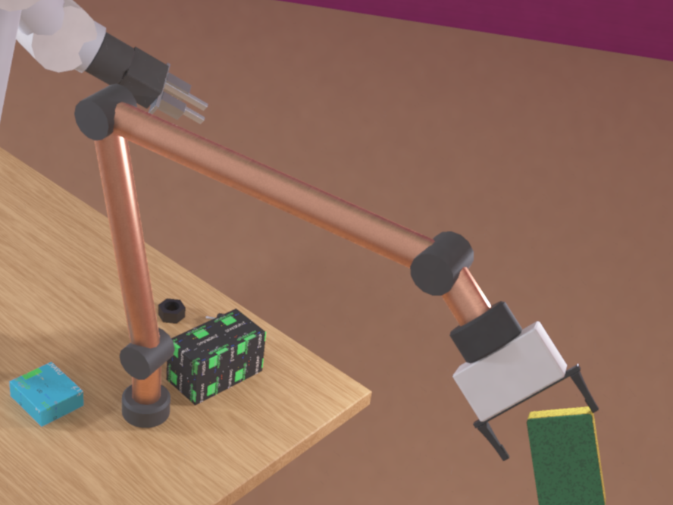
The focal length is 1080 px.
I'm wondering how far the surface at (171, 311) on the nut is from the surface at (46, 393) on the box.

27.2cm

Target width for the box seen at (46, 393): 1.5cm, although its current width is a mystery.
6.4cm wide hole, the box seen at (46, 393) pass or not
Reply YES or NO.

NO

